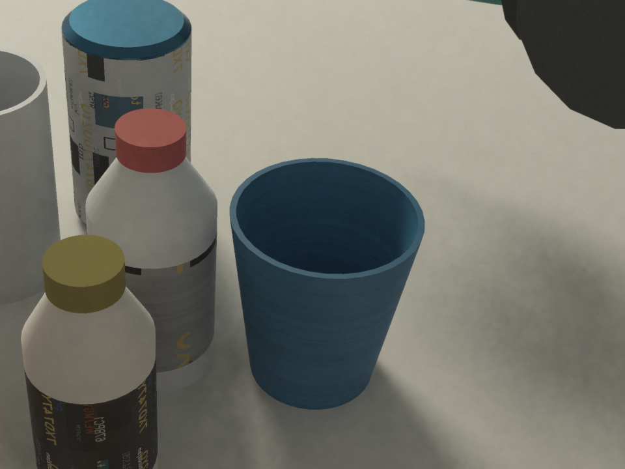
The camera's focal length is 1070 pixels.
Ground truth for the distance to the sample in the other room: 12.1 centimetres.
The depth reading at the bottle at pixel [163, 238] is 45.7 centimetres.
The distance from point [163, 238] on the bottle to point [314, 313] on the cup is 7.3 centimetres.
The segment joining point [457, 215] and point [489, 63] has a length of 19.4 centimetres.
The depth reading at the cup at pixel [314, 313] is 46.2 centimetres.
